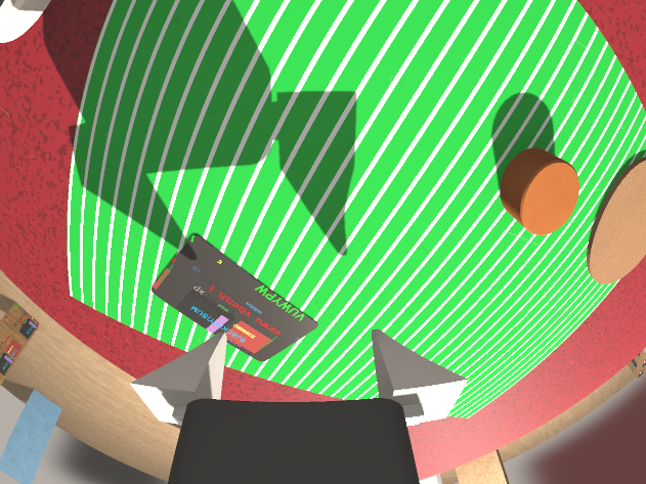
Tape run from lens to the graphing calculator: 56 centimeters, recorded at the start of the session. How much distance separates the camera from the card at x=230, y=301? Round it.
The camera is separated from the card at x=230, y=301 by 16 centimeters.

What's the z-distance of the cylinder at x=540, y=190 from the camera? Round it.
Relative to the camera, the cylinder at x=540, y=190 sits at a depth of 11 centimeters.

